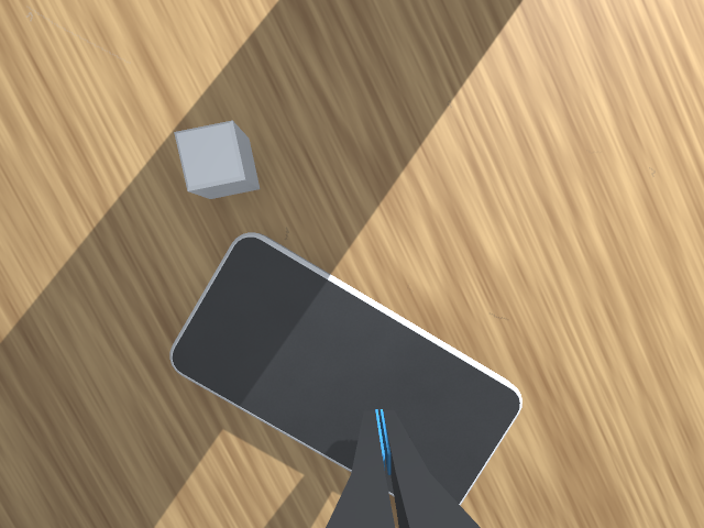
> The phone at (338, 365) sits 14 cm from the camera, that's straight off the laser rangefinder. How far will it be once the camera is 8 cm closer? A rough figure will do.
6 cm
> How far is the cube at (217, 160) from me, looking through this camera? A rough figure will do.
12 cm
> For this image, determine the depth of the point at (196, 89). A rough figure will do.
14 cm
